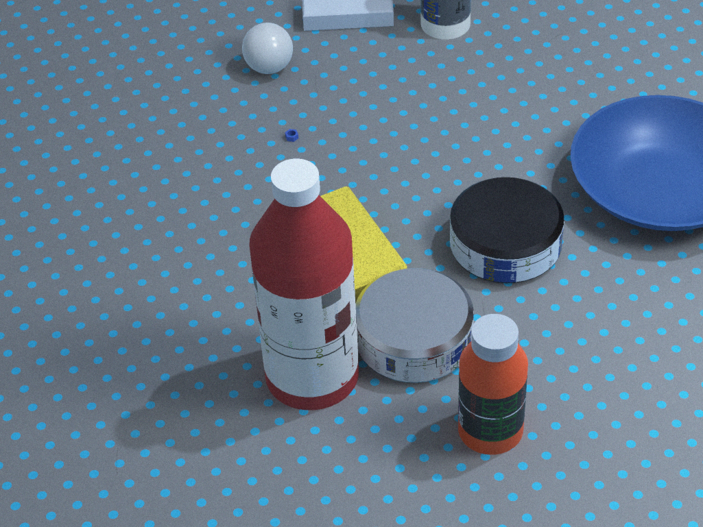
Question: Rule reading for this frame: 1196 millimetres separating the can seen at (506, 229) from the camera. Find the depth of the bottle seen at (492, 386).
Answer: approx. 1048 millimetres

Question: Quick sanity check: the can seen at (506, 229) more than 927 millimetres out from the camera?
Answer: yes

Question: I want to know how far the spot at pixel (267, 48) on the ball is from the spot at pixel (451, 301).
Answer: approx. 317 millimetres

